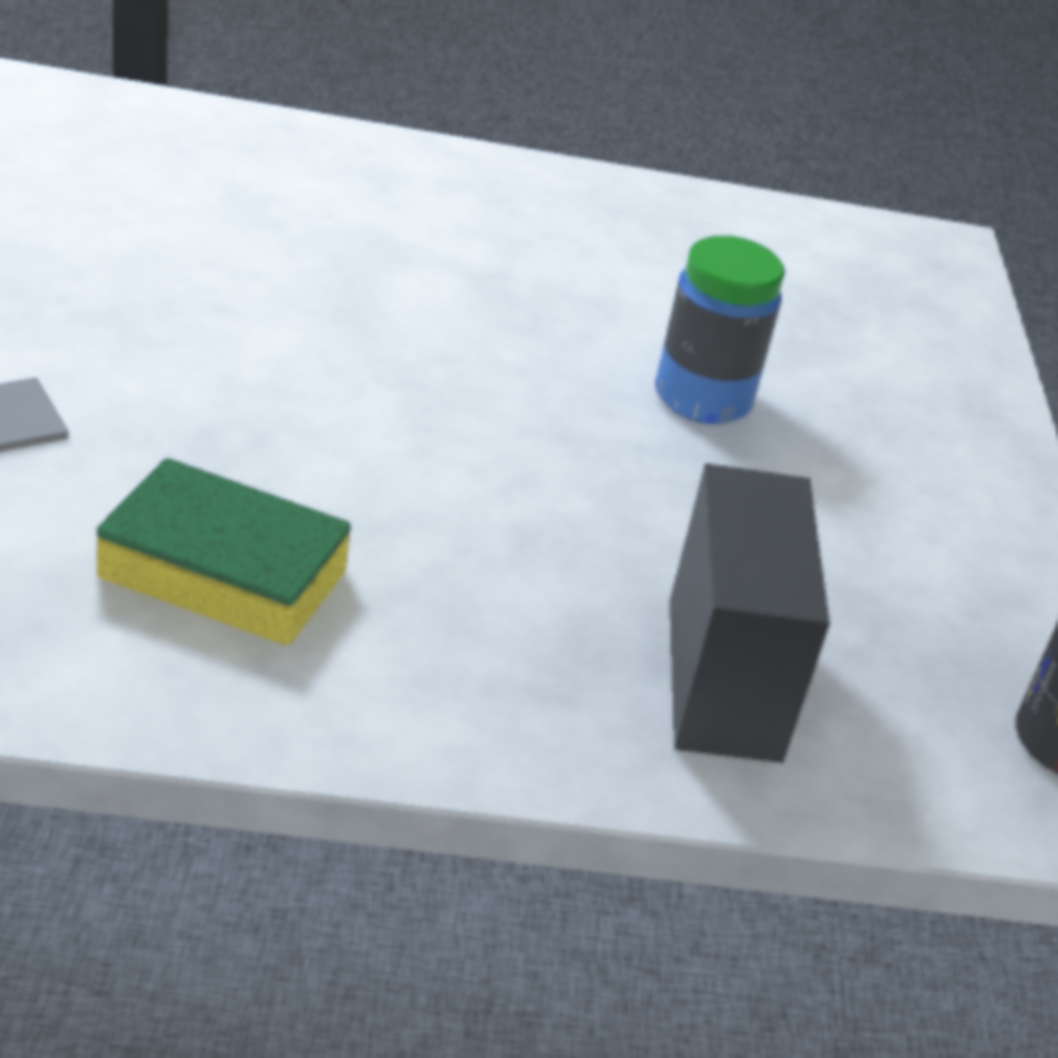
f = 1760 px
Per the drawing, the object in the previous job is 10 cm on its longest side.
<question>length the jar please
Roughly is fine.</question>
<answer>The span of the jar along its longest direction is 11 cm.</answer>
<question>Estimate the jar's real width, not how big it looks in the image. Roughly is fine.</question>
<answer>For the jar, the width is 6 cm.</answer>
